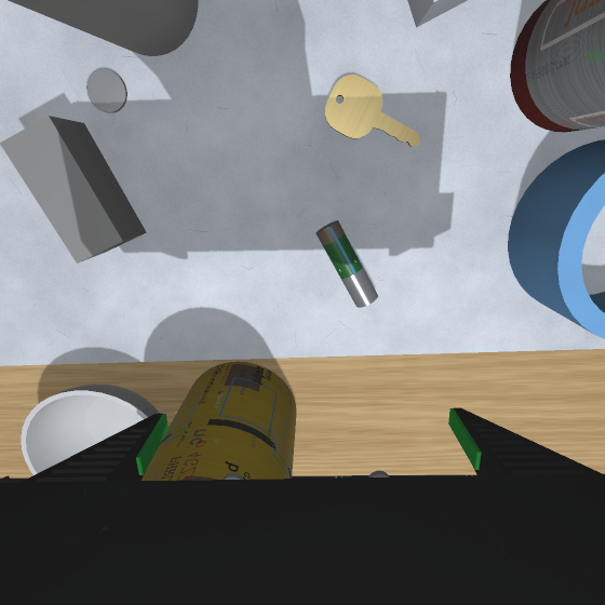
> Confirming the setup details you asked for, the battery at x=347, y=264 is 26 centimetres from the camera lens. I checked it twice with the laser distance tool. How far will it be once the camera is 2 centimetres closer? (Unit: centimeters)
24 centimetres
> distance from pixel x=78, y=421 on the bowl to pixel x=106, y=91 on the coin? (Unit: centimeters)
25.3 centimetres
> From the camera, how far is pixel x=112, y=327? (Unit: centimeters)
30 centimetres
